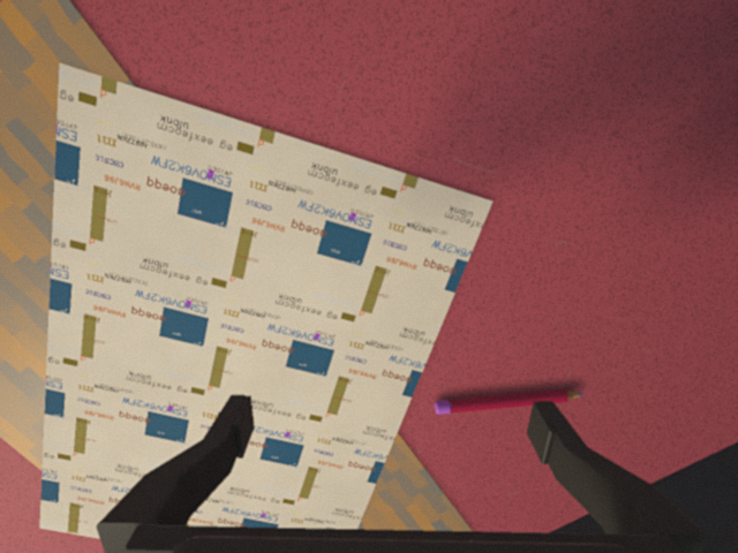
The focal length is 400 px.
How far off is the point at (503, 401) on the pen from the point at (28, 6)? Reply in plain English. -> The distance is about 0.303 metres.
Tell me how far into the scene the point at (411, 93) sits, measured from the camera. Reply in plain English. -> Roughly 0.186 metres from the viewpoint.
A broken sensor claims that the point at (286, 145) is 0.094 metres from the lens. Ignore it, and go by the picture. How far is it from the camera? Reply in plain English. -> Its depth is about 0.191 metres.
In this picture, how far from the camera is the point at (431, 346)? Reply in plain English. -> That's 0.232 metres.
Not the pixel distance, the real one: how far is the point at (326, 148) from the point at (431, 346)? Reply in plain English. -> Close to 0.124 metres.
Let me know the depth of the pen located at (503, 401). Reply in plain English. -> The pen located at (503, 401) sits about 0.24 metres away.
